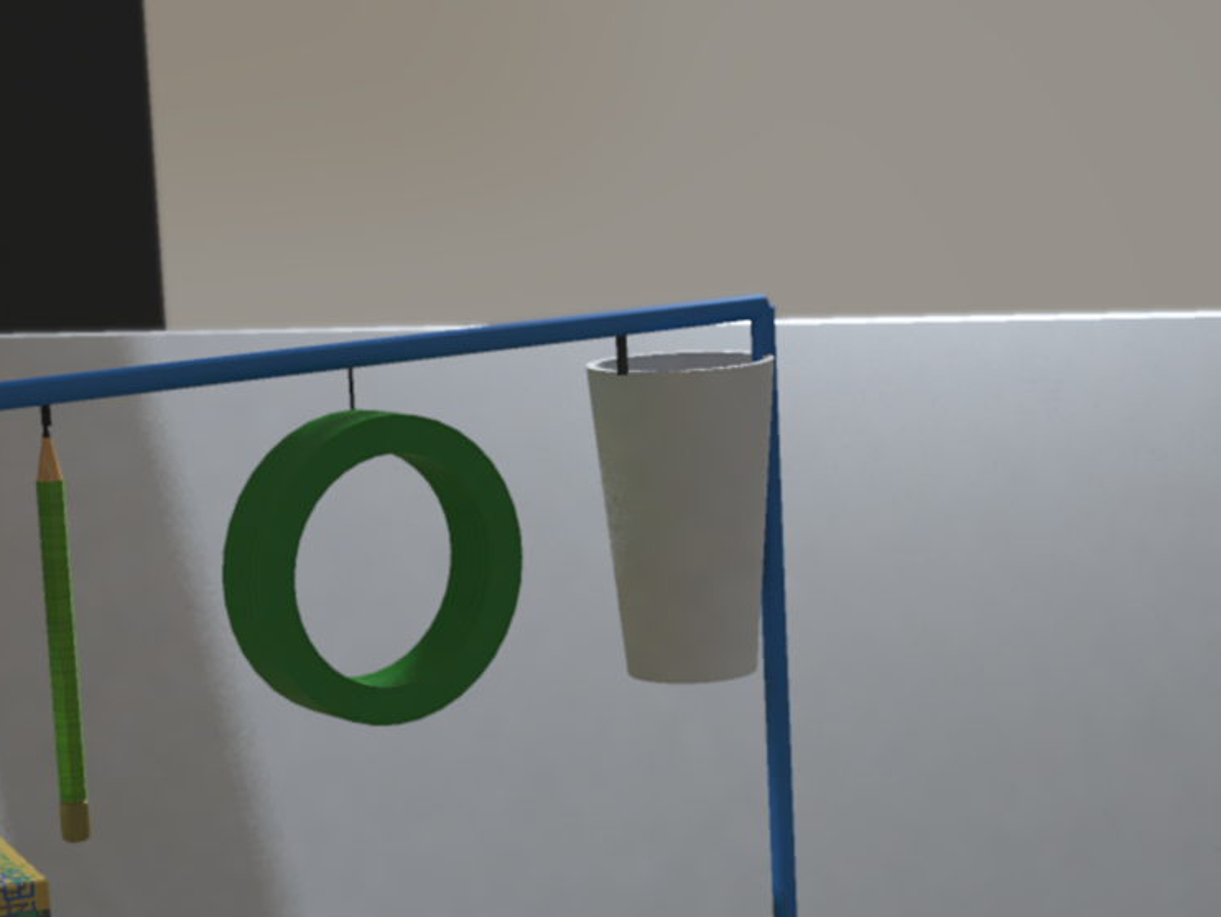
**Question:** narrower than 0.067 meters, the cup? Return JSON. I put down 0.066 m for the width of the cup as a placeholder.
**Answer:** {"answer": true}

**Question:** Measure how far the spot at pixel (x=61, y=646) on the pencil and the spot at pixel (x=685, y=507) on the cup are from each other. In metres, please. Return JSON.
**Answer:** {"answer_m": 0.237}

